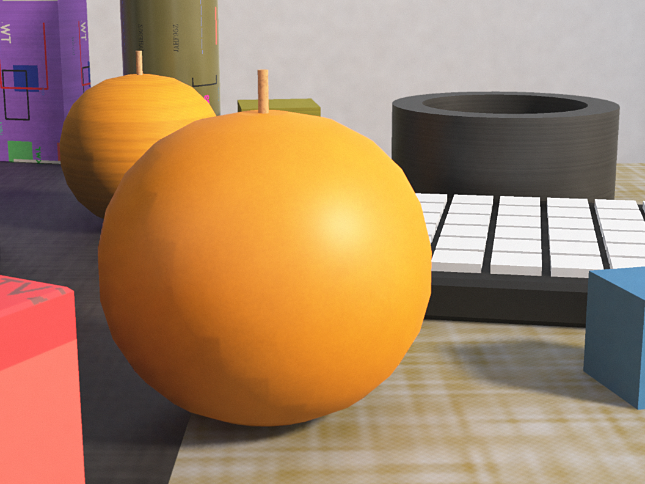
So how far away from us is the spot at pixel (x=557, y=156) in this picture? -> 471 mm.
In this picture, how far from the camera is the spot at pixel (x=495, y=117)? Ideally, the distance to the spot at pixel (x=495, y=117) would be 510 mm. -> 467 mm.
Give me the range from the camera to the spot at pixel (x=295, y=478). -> 245 mm.
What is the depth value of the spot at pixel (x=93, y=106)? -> 454 mm.
